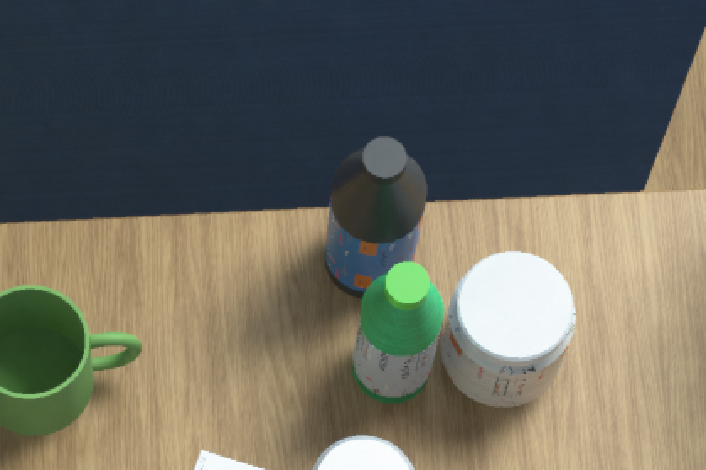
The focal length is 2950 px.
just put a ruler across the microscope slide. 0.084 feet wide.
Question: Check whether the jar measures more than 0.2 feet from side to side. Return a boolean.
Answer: True

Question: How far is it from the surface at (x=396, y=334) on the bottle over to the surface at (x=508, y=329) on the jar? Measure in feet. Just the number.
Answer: 0.3

